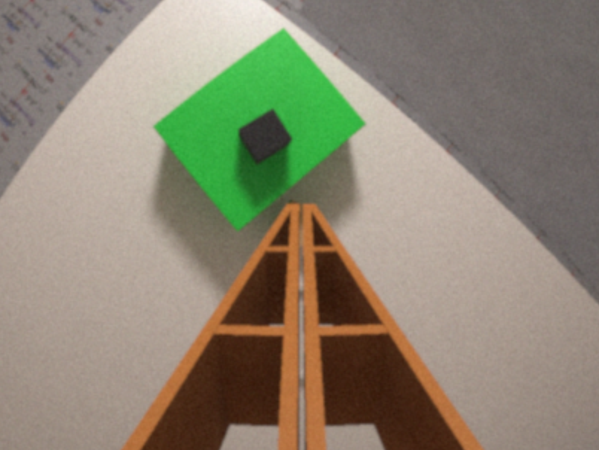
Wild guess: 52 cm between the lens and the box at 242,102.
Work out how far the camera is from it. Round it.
~37 cm
